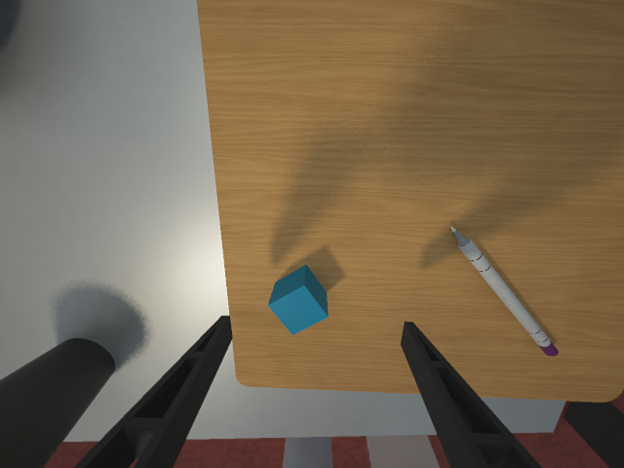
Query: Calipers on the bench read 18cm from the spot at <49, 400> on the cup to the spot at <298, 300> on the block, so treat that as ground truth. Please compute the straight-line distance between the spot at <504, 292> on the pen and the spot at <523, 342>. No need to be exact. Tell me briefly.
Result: 6cm
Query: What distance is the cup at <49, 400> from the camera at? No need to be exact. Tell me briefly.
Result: 16cm.
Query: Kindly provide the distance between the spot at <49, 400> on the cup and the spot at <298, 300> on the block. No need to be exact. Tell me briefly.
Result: It comes to 18cm.
